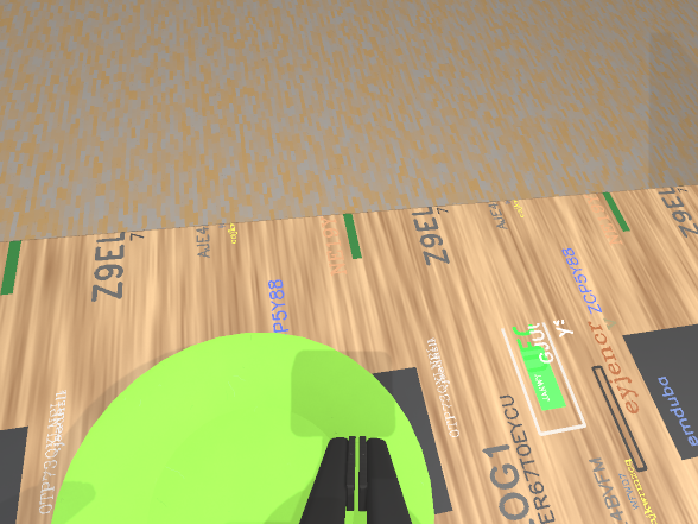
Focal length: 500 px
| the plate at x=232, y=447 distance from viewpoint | 27.1 cm |
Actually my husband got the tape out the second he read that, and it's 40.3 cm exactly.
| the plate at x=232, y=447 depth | 40.3 cm |
